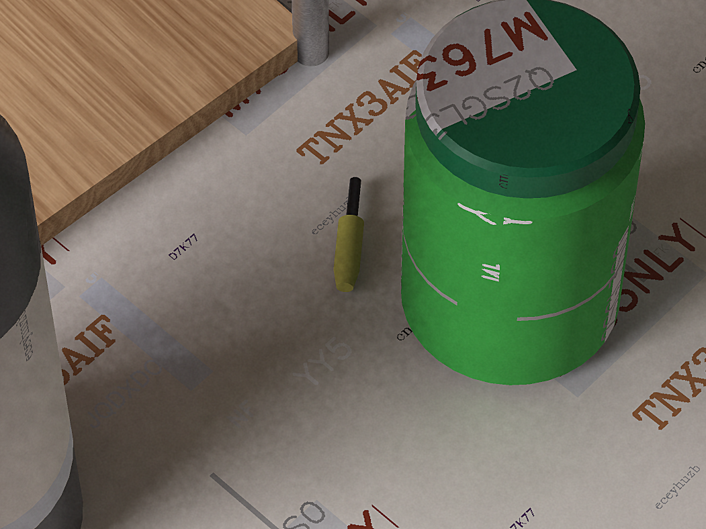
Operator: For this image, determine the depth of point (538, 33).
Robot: 87.9 centimeters
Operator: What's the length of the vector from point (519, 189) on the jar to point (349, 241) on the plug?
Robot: 12.9 centimeters
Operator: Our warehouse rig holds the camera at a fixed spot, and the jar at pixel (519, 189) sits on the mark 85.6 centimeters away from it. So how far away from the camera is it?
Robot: 85.6 centimeters
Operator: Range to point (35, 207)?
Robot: 97.6 centimeters
